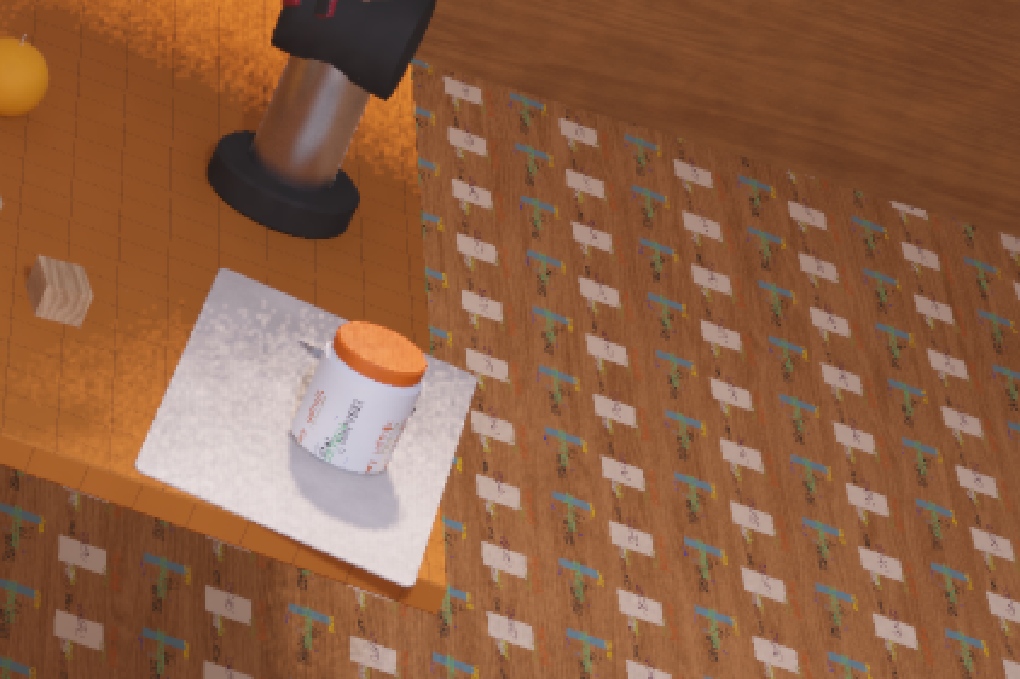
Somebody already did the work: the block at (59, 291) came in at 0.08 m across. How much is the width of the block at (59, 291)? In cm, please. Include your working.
True size: about 8.0 cm, as given
So the width is 8.0 cm.
